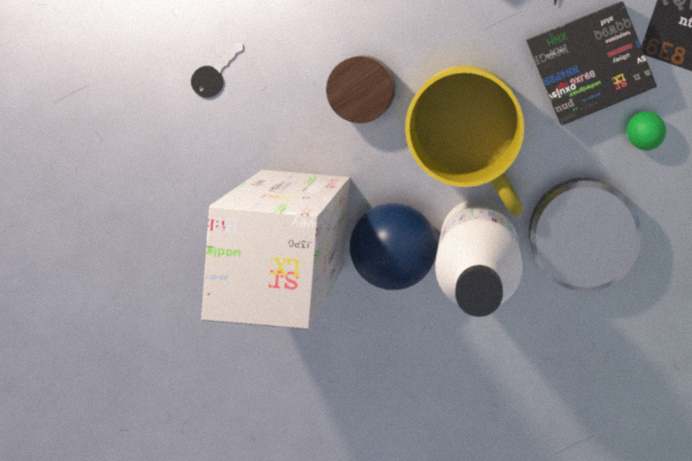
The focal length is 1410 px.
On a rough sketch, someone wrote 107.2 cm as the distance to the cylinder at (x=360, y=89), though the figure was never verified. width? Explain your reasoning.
Distance from the camera ≈ 106.4 cm
Opposite edges: (326, 89), (395, 89)
Apparent span = 395 − 326 = 69 px
True span = distance from the camera × apparent span ÷ focal length = 106.4 × 69 ÷ 1410 = 5.2 cm
